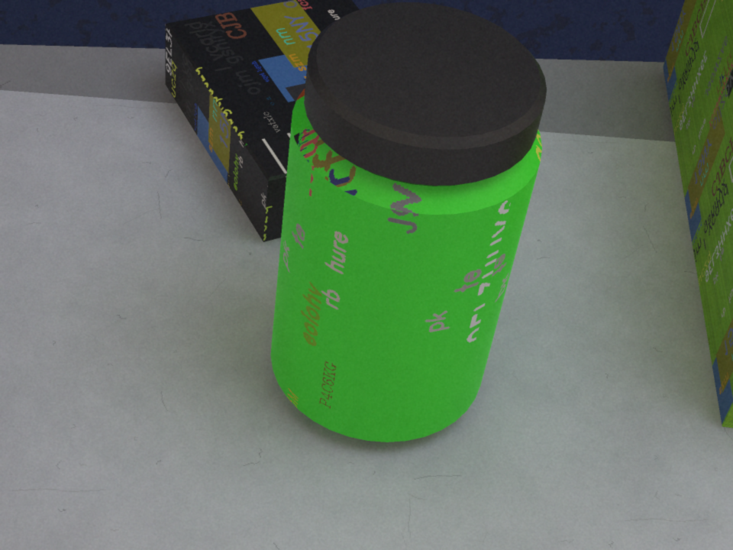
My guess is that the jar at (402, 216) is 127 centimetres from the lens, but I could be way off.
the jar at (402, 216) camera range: 31 centimetres.
